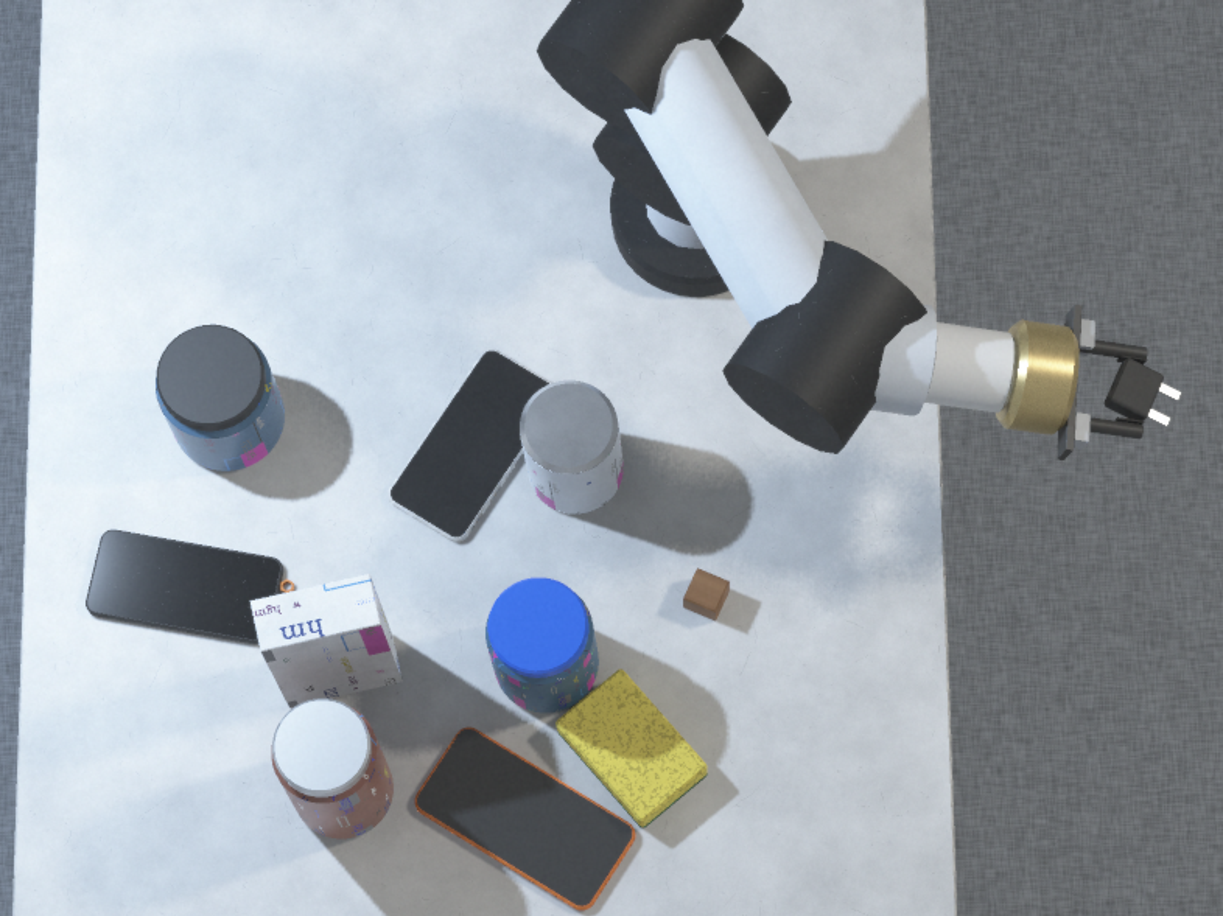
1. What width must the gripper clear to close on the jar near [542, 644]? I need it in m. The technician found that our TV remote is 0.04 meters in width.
roughly 0.08 meters
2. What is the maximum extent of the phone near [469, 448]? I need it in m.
It comes to about 0.15 meters.
